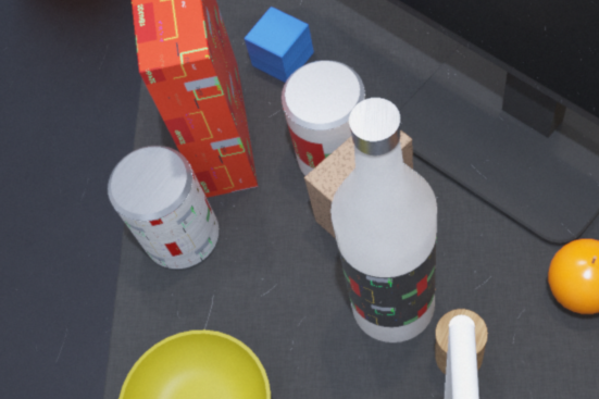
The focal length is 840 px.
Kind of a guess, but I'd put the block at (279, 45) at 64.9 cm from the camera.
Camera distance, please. 84.8 cm
